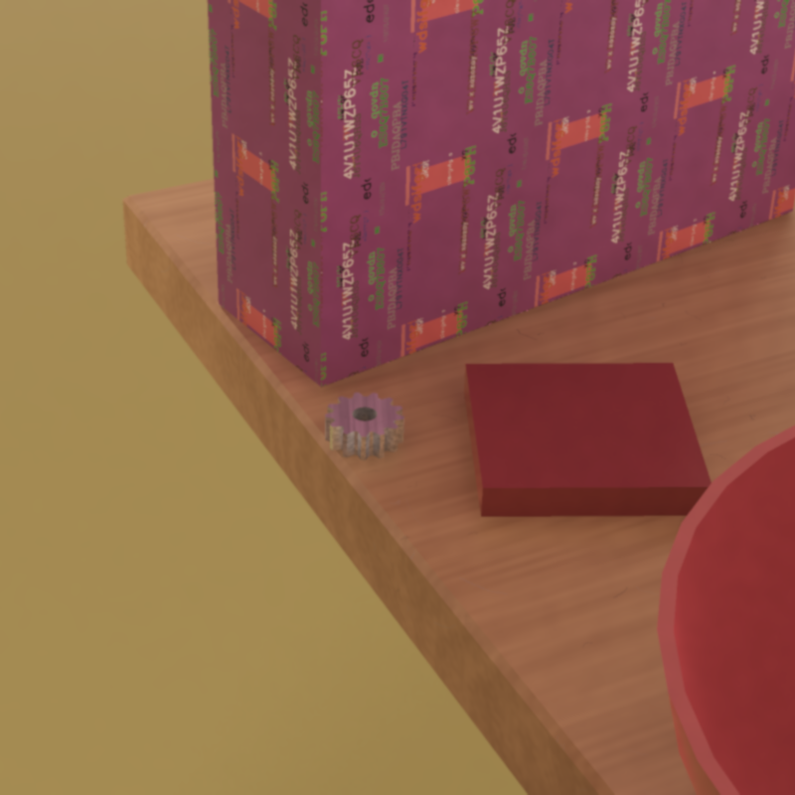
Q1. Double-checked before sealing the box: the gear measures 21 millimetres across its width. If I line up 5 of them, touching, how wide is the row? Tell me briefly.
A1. It works out to 105 millimetres.

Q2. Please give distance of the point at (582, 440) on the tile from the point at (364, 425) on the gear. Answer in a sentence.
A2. As the crow flies, the point at (582, 440) on the tile to the point at (364, 425) on the gear is 59 millimetres.

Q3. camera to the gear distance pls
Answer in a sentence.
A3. Relative to the camera, the gear sits at a depth of 484 millimetres.

